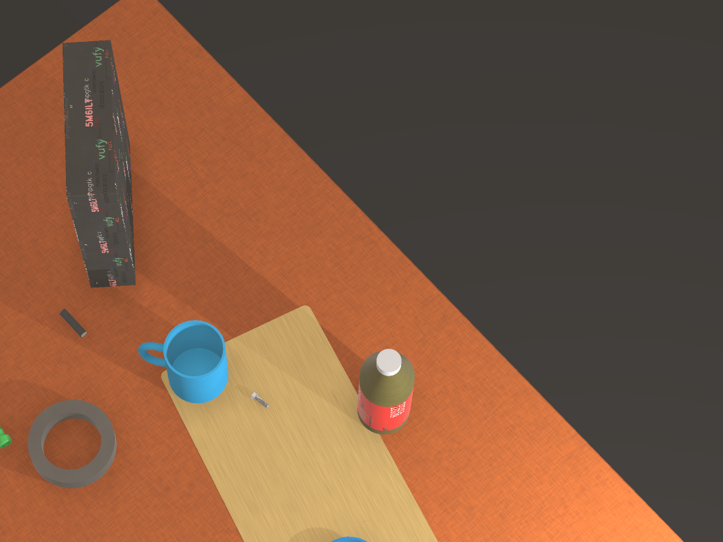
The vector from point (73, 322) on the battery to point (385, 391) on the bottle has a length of 0.45 meters.
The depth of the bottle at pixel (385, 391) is 2.38 meters.
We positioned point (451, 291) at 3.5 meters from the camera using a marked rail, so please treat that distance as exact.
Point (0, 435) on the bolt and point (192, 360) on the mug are 0.26 meters apart.
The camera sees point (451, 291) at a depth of 3.5 meters.
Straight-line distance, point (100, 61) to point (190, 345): 0.4 meters.
